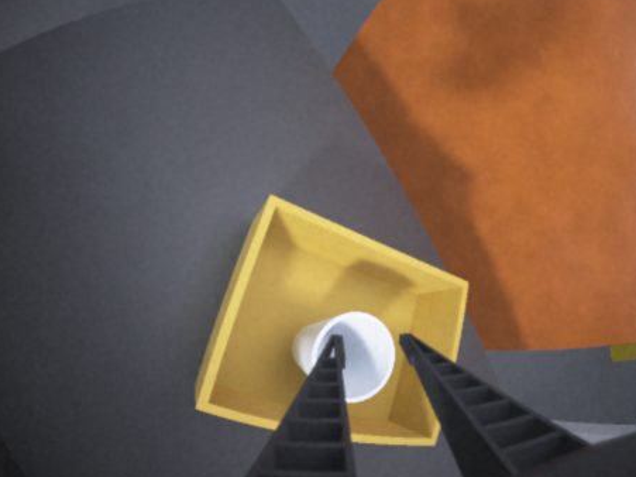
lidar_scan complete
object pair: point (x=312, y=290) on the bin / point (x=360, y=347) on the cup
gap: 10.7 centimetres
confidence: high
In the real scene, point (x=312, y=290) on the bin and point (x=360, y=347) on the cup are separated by 10.7 centimetres, point to point.
